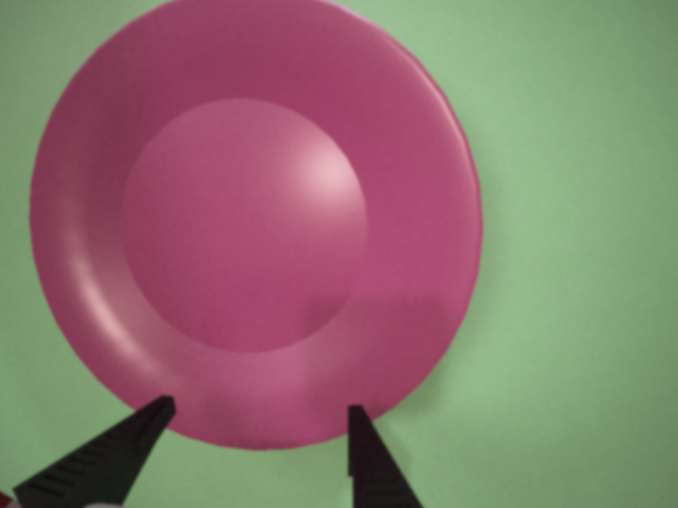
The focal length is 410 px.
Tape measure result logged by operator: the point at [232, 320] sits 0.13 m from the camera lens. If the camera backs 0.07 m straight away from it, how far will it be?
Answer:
0.2 m
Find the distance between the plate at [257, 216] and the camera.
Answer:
0.122 m
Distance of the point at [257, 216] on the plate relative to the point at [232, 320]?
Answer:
0.036 m
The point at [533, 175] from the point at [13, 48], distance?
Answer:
0.201 m
